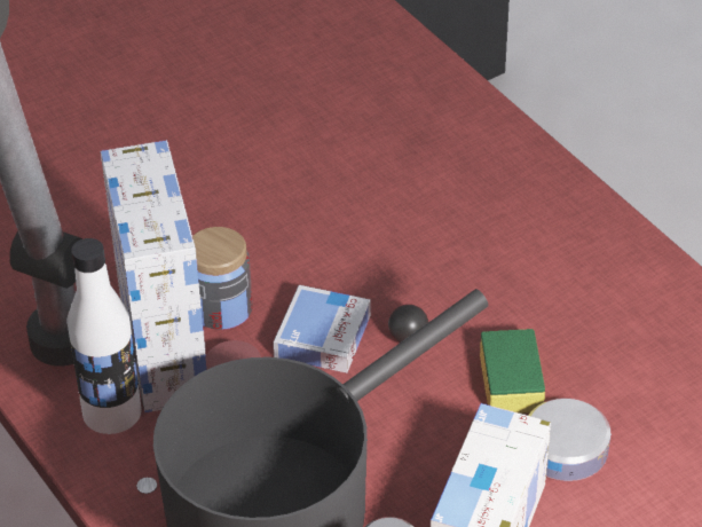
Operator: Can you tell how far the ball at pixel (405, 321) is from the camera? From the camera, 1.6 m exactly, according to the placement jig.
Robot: 1.6 m
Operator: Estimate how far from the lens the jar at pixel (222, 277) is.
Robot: About 1.59 m
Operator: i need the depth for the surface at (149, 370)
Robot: About 1.54 m
